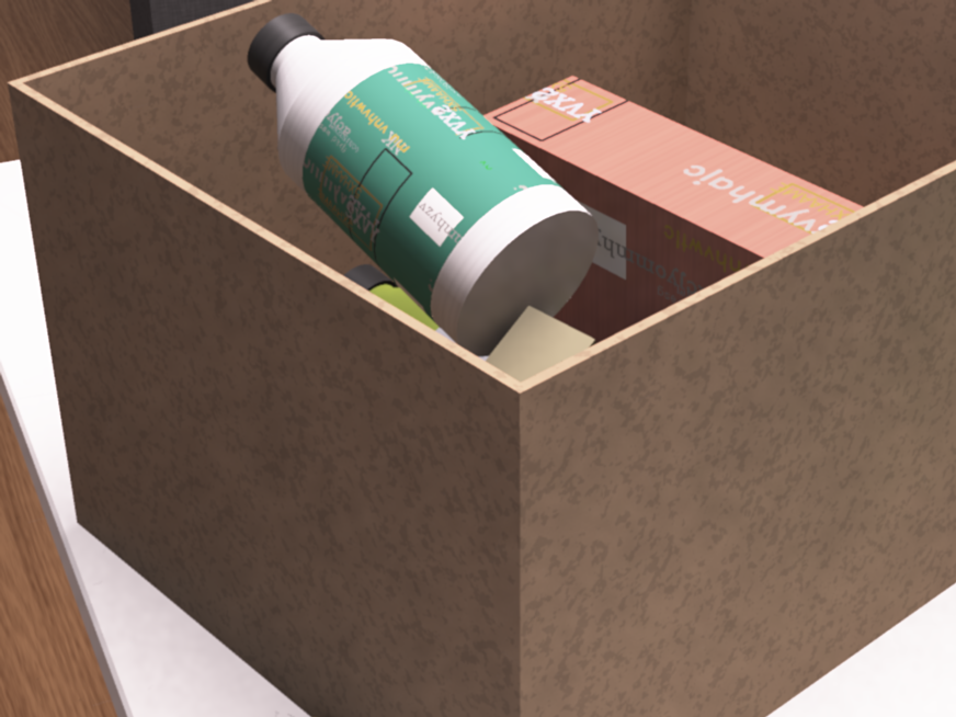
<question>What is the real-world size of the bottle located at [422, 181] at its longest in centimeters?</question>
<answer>16.4</answer>
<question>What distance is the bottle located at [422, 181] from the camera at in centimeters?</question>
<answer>72.1</answer>
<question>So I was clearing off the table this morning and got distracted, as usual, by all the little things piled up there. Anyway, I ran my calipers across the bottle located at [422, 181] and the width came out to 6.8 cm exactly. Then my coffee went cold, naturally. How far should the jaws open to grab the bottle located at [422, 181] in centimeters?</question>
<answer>6.8</answer>
